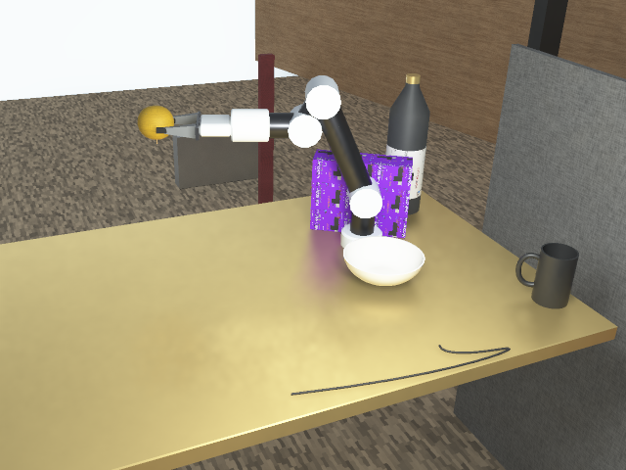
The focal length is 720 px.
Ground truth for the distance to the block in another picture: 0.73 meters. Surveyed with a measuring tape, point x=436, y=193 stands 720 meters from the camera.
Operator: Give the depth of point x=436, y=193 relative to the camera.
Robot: That 720 meters doesn't fit this picture. I'd estimate 3.92 meters.
